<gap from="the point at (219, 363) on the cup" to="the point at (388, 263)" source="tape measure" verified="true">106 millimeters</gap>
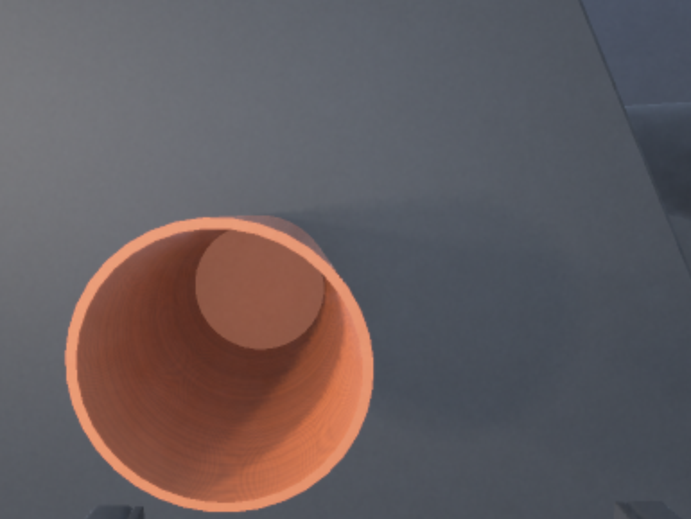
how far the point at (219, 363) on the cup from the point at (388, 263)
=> 106 millimeters
